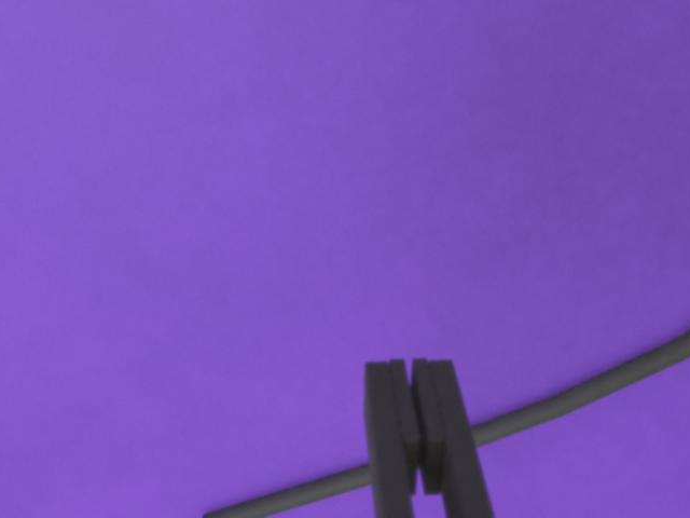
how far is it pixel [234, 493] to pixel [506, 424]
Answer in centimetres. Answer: 8.3
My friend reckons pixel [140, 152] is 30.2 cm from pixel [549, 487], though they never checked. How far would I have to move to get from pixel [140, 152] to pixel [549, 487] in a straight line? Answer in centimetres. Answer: 15.6
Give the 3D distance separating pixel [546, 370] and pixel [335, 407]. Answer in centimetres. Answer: 5.9
